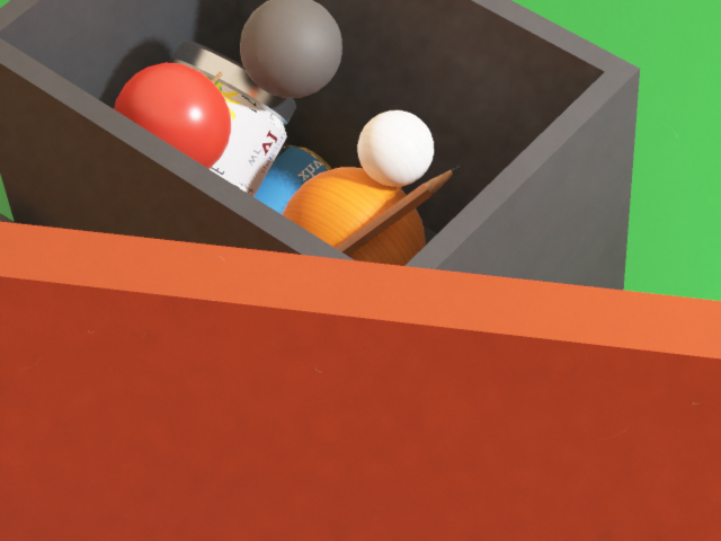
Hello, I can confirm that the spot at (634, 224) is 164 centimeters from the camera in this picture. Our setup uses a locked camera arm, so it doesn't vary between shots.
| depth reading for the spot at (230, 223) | 131 centimeters |
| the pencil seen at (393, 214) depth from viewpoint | 140 centimeters |
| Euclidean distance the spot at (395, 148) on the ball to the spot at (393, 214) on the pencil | 5 centimeters |
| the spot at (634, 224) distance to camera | 164 centimeters |
